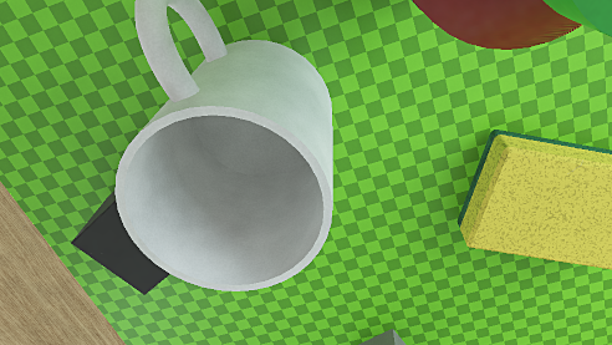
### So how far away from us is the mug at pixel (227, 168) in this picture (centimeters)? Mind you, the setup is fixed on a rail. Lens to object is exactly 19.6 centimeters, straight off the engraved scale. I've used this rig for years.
19.6 centimeters

